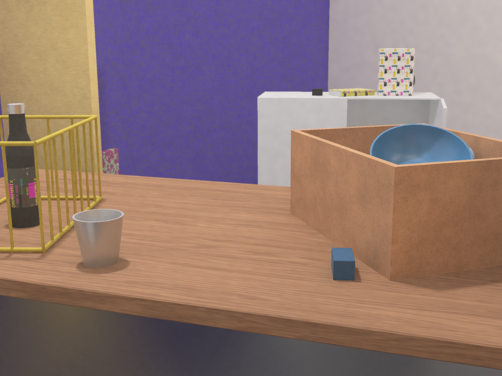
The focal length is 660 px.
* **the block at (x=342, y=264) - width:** 0.035 m.
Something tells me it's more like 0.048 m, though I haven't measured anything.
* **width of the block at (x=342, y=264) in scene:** 0.035 m.
